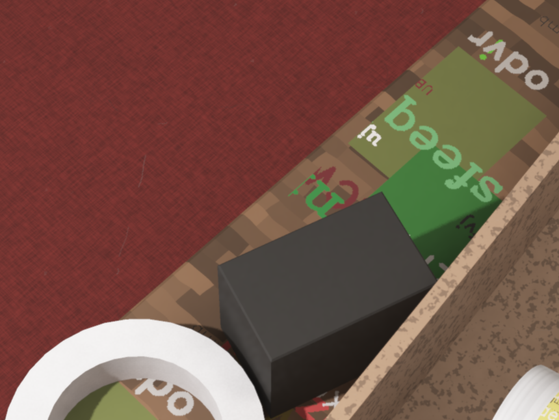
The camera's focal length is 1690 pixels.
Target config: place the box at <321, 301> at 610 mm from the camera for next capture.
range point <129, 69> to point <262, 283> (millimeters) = 910
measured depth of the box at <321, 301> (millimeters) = 698
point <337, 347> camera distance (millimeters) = 708
